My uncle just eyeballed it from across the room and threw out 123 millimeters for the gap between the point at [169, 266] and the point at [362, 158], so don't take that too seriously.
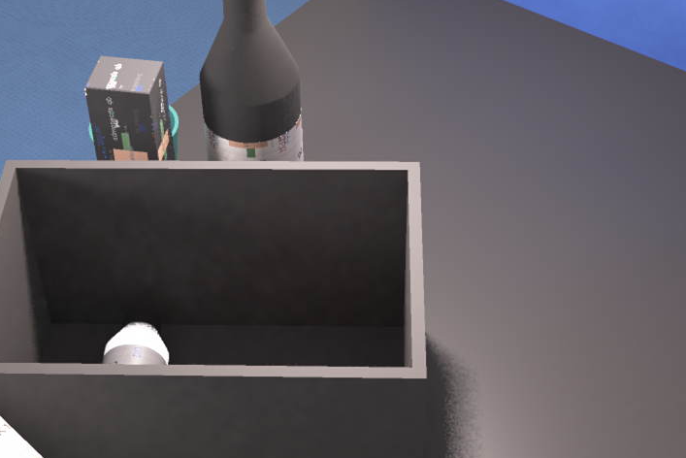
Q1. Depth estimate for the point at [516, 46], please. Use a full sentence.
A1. The point at [516, 46] has a depth from the camera of 1367 millimeters.

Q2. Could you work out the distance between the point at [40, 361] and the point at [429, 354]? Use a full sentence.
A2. The distance from the point at [40, 361] to the point at [429, 354] is 303 millimeters.

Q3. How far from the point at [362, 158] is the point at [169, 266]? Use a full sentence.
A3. The vector from the point at [169, 266] to the point at [362, 158] has a length of 262 millimeters.

